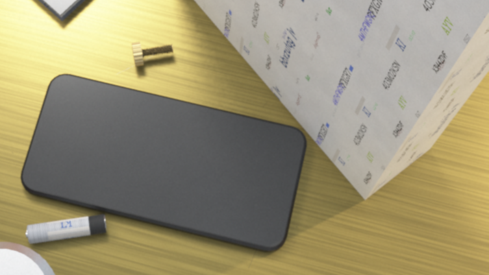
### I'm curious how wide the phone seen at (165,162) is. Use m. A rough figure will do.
0.08

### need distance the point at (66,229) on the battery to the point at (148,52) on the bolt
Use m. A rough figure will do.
0.12

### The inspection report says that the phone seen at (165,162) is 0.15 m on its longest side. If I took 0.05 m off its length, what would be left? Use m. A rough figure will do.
0.1

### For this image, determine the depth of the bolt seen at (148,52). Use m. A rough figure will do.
0.61

